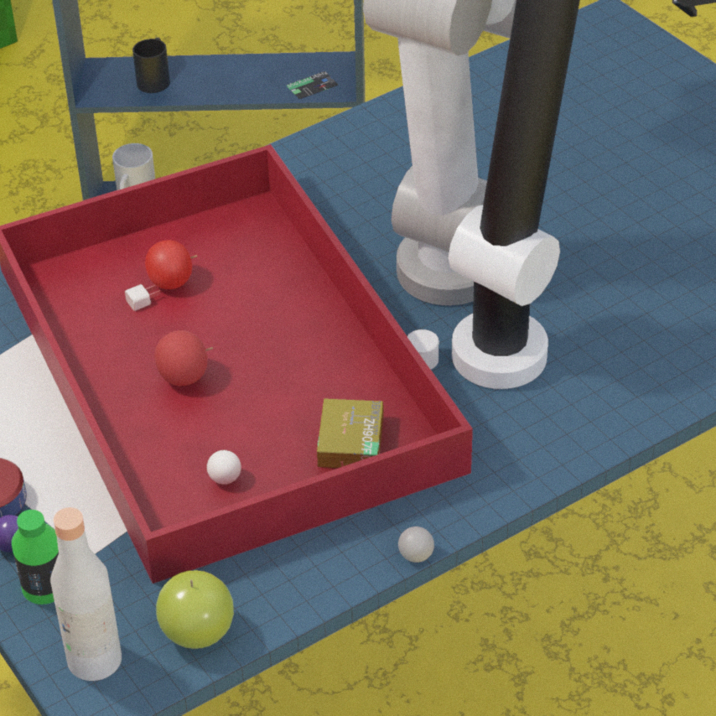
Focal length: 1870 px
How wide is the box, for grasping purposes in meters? 0.07
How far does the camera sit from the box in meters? 2.22
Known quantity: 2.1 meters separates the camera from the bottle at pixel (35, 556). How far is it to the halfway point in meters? 1.05
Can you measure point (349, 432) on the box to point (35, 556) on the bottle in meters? 0.43
